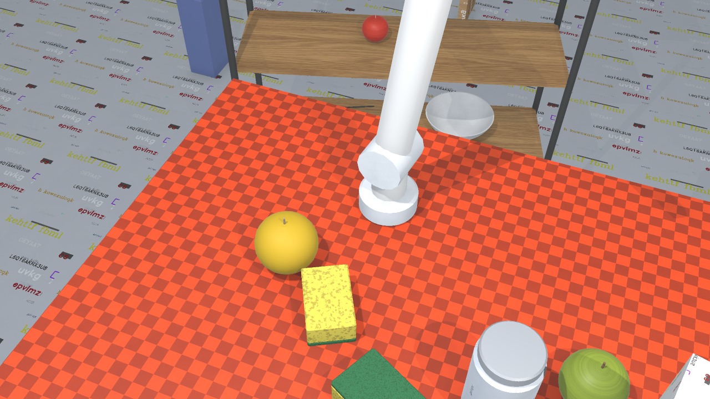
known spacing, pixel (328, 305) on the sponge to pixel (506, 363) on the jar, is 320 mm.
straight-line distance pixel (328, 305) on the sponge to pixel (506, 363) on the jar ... 320 mm.
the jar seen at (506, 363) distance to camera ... 888 mm.
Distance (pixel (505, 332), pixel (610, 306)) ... 335 mm.
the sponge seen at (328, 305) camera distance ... 1099 mm.
